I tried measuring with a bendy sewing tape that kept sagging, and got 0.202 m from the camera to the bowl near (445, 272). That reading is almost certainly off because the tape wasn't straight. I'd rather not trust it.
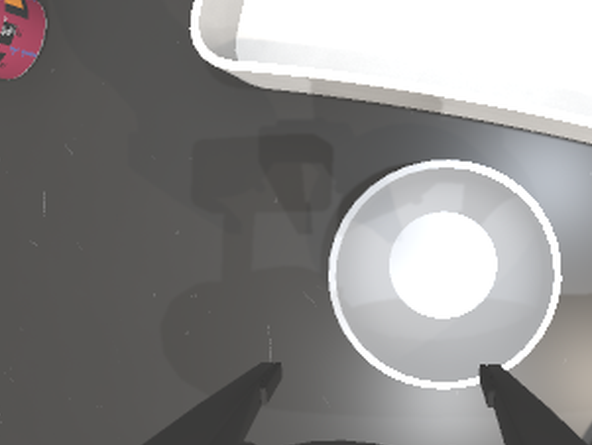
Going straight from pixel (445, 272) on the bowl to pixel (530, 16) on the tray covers 0.132 m.
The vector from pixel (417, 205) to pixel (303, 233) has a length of 0.058 m.
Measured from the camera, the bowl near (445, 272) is 0.229 m away.
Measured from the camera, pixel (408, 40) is 0.225 m away.
